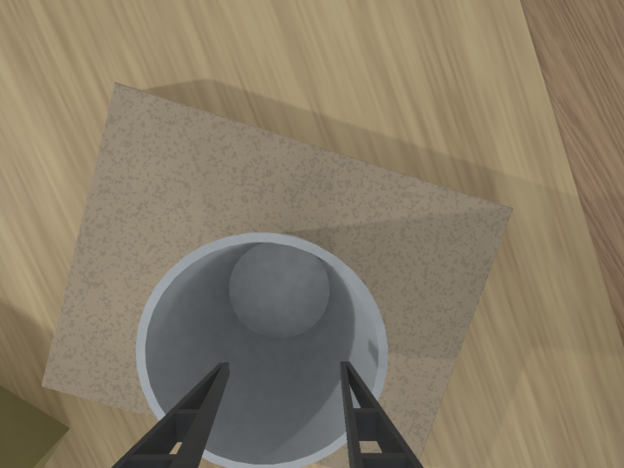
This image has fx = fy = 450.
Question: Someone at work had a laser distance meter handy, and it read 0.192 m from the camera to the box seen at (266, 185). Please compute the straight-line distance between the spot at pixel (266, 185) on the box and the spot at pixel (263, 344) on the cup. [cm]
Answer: It comes to 6.8 cm.

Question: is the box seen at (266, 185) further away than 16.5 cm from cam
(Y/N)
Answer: Y

